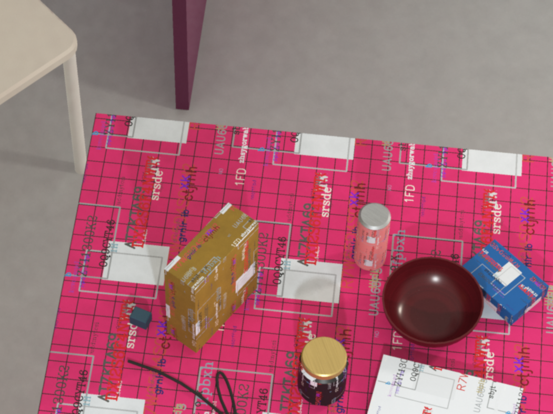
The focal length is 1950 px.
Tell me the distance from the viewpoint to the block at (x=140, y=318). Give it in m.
3.2 m
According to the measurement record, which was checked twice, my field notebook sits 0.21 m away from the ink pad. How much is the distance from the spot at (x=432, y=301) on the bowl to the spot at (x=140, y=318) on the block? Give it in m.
0.5 m
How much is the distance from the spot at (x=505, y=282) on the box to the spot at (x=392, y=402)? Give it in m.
0.3 m
